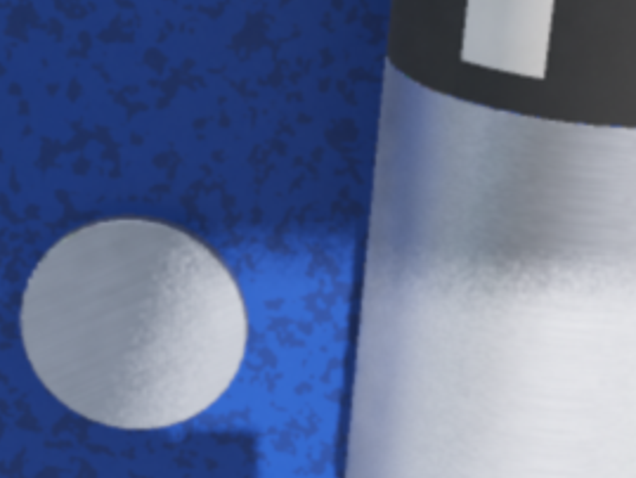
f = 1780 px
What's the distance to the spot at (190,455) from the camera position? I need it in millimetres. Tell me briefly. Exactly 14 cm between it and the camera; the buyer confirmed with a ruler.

Using the given value, 140 mm.

